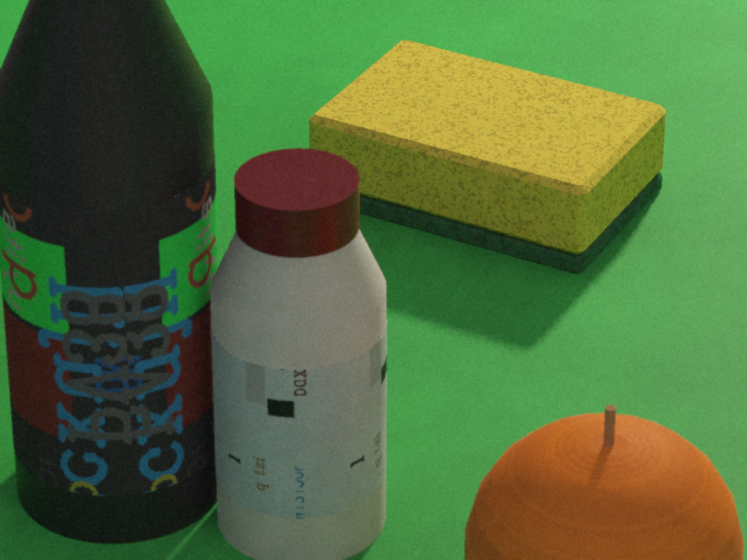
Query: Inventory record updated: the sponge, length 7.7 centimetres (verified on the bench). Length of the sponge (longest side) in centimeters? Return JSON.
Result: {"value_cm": 7.7}
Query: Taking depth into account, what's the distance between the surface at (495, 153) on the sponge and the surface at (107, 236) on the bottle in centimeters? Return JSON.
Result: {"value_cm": 14}
